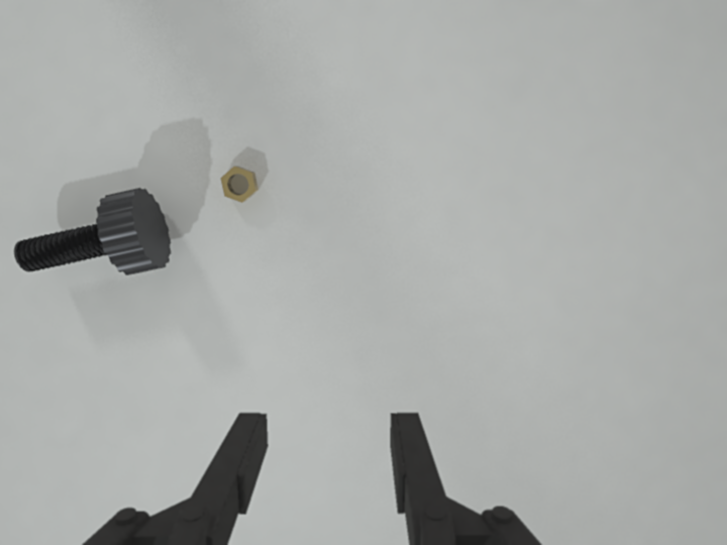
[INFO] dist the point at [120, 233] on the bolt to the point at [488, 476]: 28.9 centimeters
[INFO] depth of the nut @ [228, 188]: 30.8 centimeters
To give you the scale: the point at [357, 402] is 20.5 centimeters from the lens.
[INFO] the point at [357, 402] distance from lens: 20.5 centimeters
